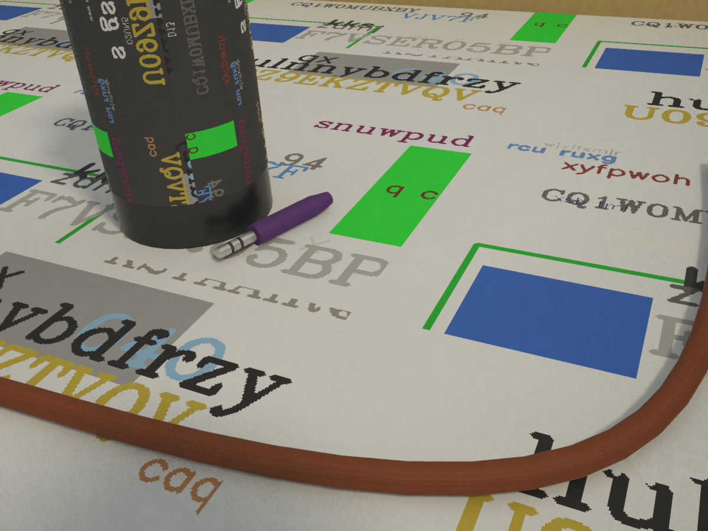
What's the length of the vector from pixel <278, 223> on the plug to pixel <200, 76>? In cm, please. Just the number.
4.9

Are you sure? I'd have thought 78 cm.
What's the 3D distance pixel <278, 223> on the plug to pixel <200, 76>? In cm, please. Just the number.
4.9

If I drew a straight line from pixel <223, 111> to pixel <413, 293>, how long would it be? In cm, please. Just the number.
7.5

